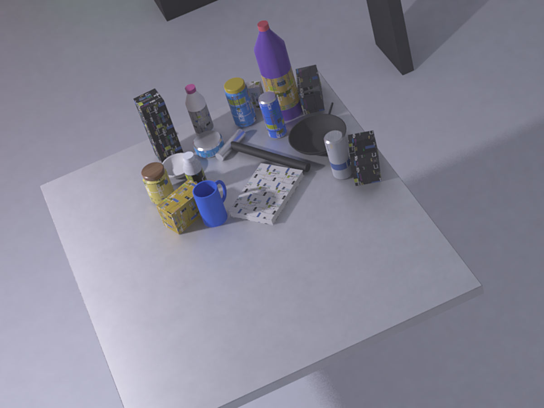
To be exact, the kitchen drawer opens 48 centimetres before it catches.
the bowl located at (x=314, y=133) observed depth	341 centimetres
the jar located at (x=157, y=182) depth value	328 centimetres
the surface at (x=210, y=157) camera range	344 centimetres
